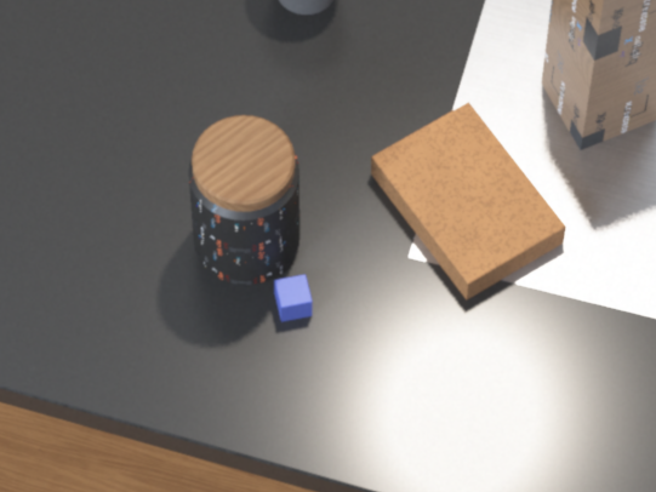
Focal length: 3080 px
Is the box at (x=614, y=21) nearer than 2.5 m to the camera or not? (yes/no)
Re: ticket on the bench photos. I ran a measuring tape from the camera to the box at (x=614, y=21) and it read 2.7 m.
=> No.
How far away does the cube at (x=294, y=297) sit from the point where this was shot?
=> 2.8 m.
